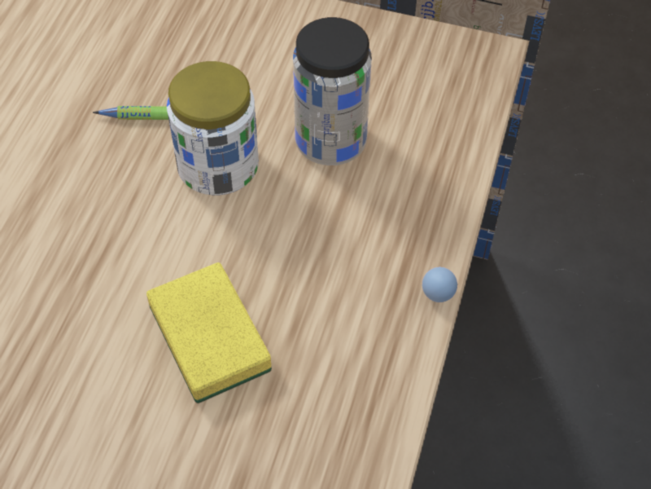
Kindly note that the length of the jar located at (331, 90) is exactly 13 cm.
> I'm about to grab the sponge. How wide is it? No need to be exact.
7 cm wide.
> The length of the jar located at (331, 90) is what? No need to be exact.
13 cm.
